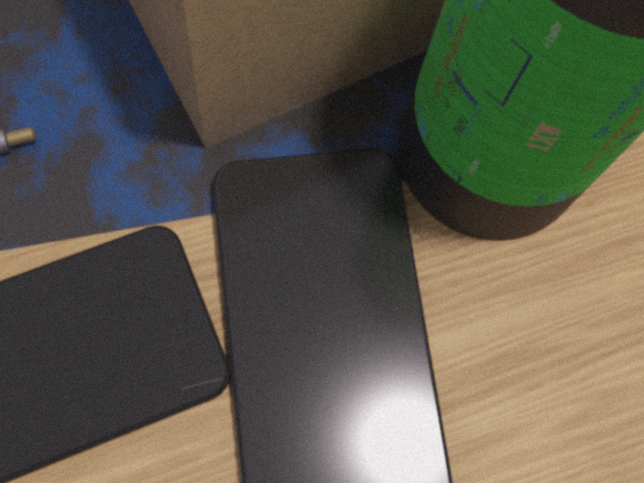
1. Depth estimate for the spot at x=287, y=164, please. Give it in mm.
The camera is 338 millimetres from the spot at x=287, y=164.
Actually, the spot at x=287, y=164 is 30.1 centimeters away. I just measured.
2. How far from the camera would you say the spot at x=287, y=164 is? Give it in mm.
The depth is 301 millimetres.
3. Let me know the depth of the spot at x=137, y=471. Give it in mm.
The depth is 274 millimetres.
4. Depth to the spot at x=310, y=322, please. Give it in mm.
That's 284 millimetres.
